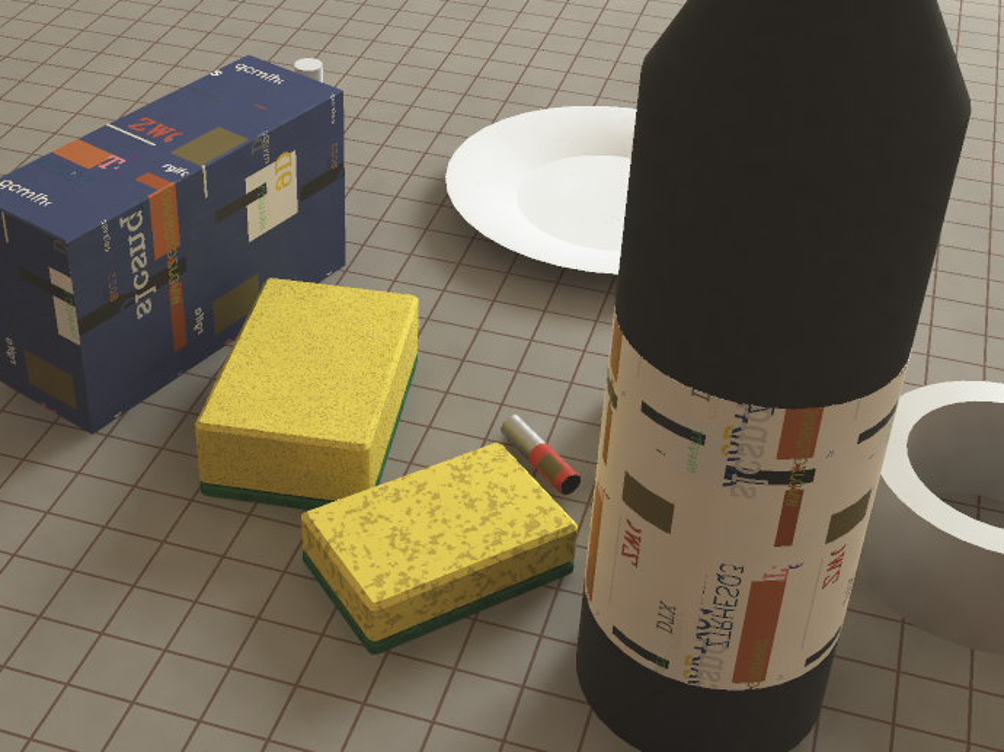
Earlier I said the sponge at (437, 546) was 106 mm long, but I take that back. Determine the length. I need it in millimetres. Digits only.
92
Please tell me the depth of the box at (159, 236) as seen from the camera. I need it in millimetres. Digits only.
634
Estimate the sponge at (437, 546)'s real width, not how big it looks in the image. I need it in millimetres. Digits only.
60
